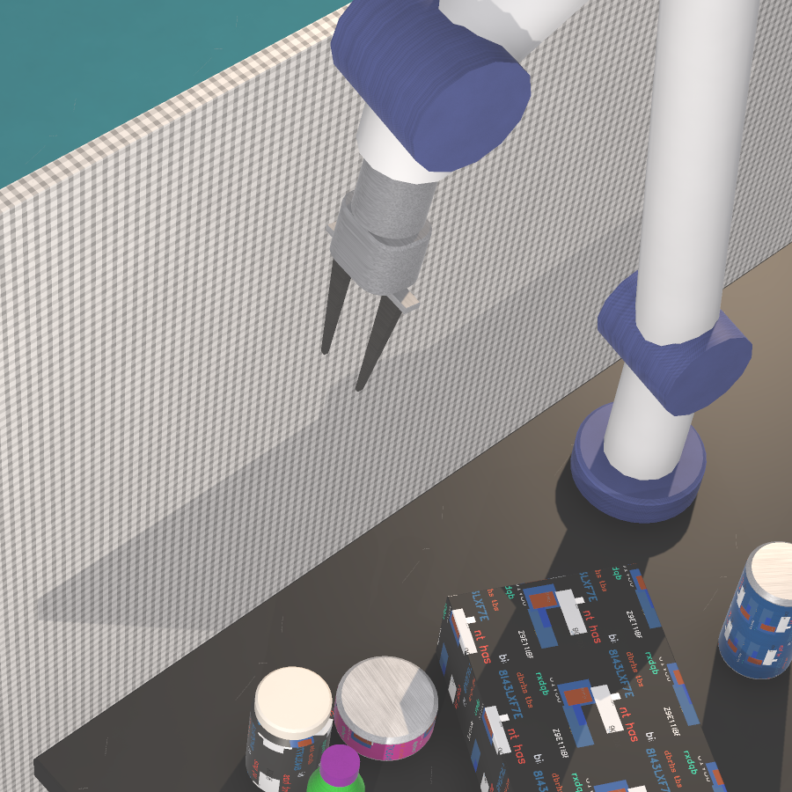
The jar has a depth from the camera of 189 cm.
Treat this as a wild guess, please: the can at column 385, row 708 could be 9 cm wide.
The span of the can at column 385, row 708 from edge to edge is 8 cm.
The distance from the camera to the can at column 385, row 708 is 200 cm.
